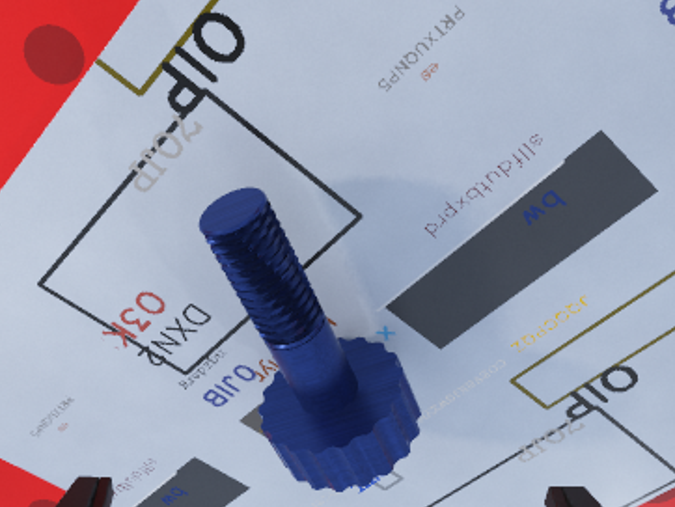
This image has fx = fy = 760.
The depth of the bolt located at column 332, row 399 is 22.4 centimeters.
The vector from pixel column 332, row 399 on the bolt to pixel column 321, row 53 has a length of 9.7 centimeters.
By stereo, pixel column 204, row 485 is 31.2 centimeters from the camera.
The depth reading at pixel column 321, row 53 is 21.3 centimeters.
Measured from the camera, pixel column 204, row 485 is 31.2 centimeters away.
